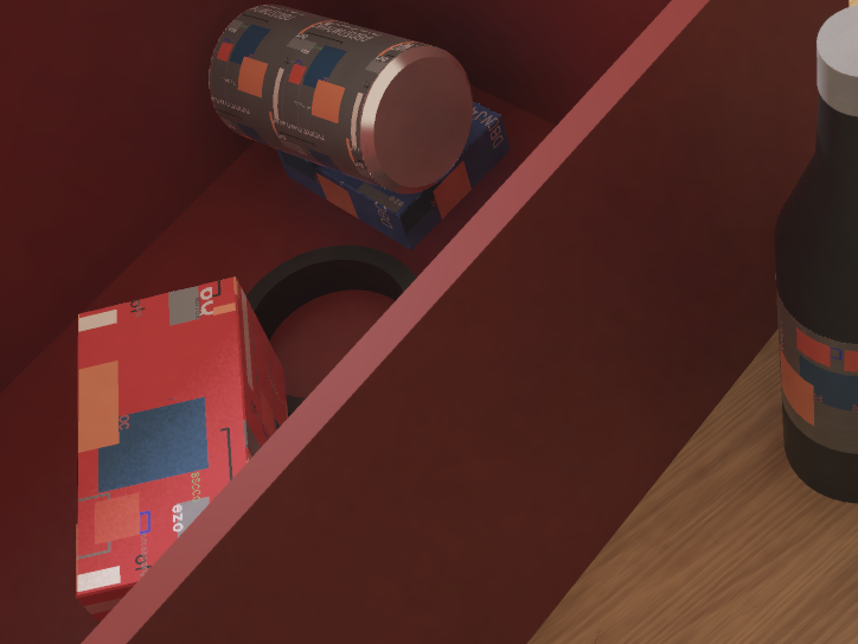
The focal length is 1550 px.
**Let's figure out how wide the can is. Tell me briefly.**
About 2.5 inches.

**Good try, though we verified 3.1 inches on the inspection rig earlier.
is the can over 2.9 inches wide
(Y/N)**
Y

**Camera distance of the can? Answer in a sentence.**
The camera is 32.7 inches from the can.

